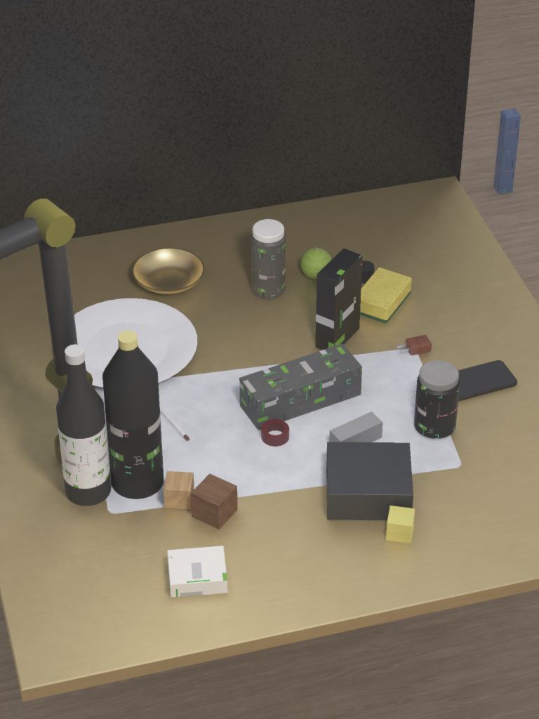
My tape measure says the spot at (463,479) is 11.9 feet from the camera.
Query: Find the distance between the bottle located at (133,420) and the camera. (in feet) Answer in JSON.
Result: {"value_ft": 11.3}
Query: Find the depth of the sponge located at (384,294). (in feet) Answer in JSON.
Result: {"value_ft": 13.3}
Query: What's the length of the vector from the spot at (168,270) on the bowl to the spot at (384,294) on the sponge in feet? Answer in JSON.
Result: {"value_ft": 1.8}
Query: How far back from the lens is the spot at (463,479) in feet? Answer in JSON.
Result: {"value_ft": 11.9}
